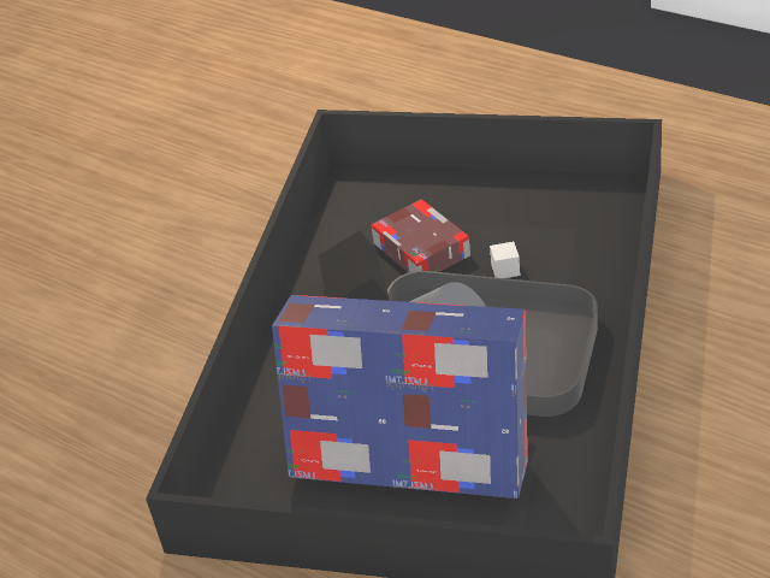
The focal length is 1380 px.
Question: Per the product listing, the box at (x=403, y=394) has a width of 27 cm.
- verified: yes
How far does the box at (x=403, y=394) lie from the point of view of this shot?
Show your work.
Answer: True size ≈ 27.0 cm, as given
Edges: (279, 389), (526, 404)
Size in pixels = sqrt((526 - 279)^2 + (404 - 389)^2) = 247 px
Distance from the camera = focal length * true size / size in pixels = 1380 * 27.0 / 247 = 150.9 cm
